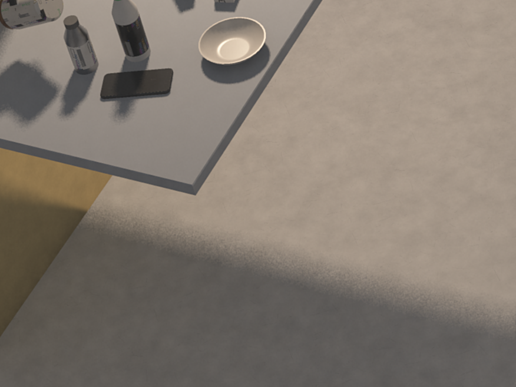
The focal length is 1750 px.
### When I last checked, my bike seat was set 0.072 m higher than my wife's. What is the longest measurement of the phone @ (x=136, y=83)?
Probably 0.15 m.

